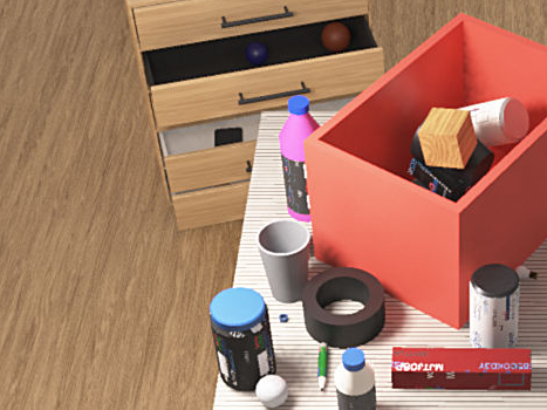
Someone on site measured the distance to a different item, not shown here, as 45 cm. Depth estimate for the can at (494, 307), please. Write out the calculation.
Actual size: about 11.6 cm
Edge pixels: (493, 346), (496, 263)
Size in the image = sqrt((496 - 493)^2 + (346 - 263)^2) = 83 px
Focal length: about 1370 px
Depth = focal length * actual size / size in the image = 1370 * 11.6 / 83 = 191.5 cm
